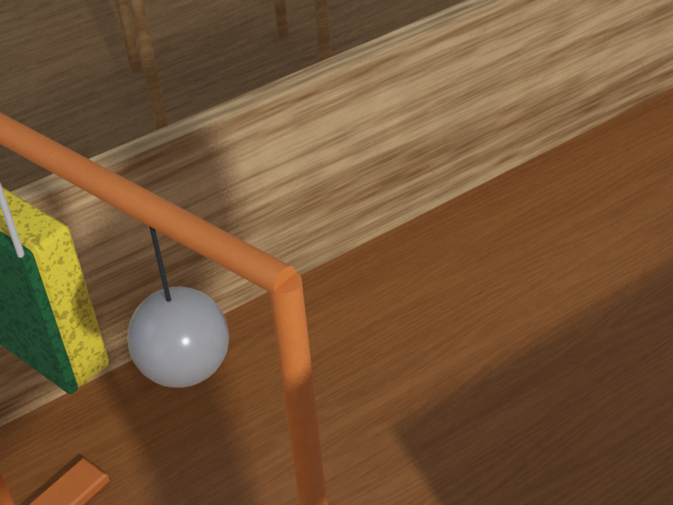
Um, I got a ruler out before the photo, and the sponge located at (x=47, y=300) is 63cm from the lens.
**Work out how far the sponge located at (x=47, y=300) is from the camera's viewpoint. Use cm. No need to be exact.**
63cm

